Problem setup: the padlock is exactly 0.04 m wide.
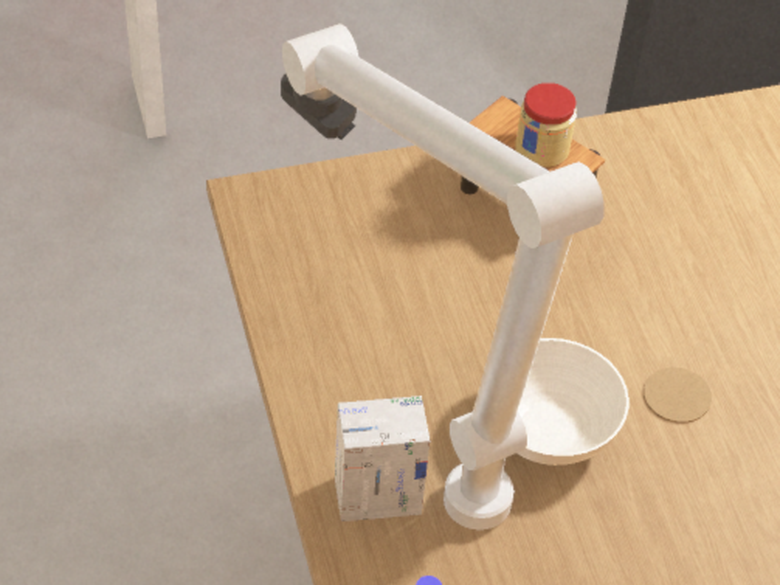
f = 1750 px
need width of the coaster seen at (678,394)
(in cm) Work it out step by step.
Distance from the camera ≈ 228.3 cm
Opposite edges: (644, 395), (710, 395)
Size in pixels = 710 - 644 = 66 px
Real size = distance from the camera × size in pixels / focal length = 228.3 × 66 / 1750 = 8.6 cm
